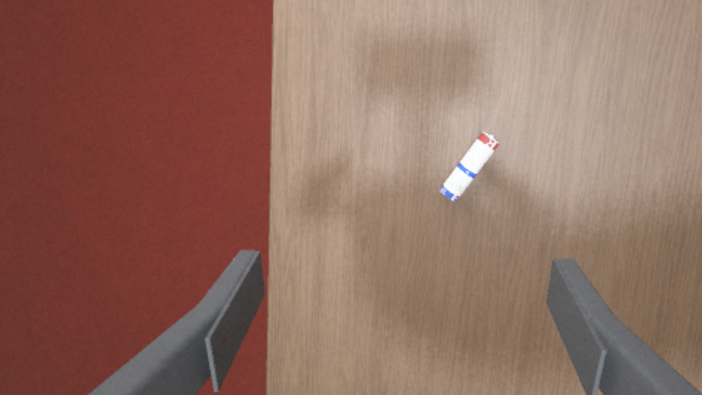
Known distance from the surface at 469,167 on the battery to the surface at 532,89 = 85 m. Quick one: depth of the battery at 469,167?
Approximately 402 mm
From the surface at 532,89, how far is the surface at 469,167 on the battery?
Roughly 85 mm. The 85 m figure must have the wrong number or unit.
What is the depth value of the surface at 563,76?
Approximately 384 mm
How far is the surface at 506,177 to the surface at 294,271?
Approximately 227 mm
